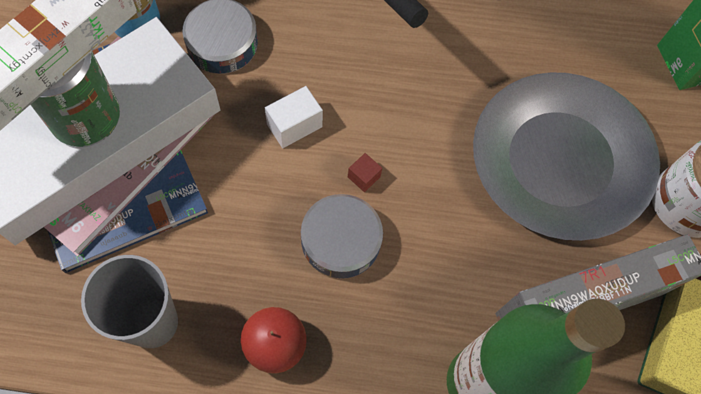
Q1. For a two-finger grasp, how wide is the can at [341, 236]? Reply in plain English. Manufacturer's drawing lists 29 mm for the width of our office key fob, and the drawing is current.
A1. The physical width of the can at [341, 236] comes out to 83 mm.

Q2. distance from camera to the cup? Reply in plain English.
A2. In camera coordinates, the cup has a depth of 723 mm.

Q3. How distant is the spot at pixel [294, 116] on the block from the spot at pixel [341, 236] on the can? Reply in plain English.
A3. In the real scene, the spot at pixel [341, 236] on the can and the spot at pixel [294, 116] on the block are separated by 143 mm, point to point.

